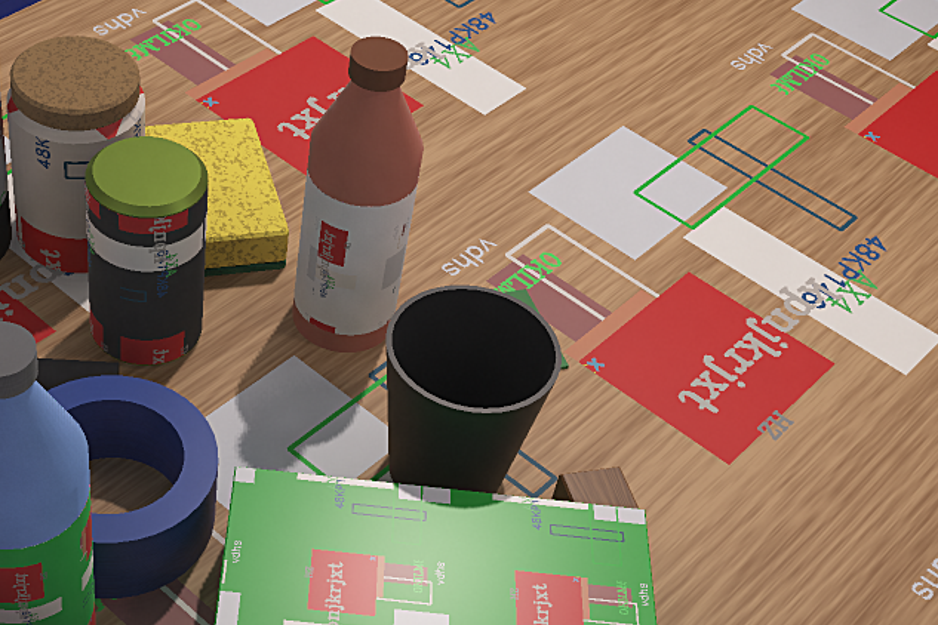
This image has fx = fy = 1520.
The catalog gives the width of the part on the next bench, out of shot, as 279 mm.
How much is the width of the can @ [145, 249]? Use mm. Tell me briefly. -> Around 64 mm across.
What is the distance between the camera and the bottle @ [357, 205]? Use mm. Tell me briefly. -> Somewhere near 818 mm.
